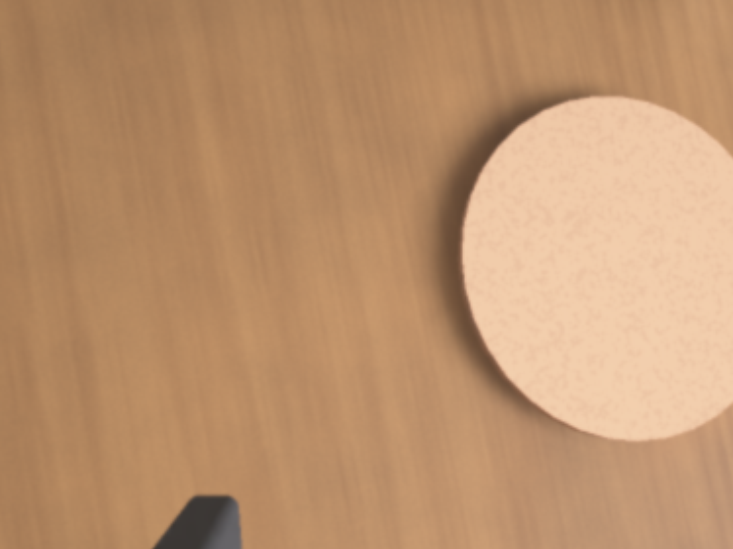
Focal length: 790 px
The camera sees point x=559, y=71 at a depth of 24 centimeters.
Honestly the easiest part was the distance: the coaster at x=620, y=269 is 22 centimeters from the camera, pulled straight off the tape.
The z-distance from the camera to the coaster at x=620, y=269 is 22 centimeters.
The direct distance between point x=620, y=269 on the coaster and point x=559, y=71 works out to 6 centimeters.
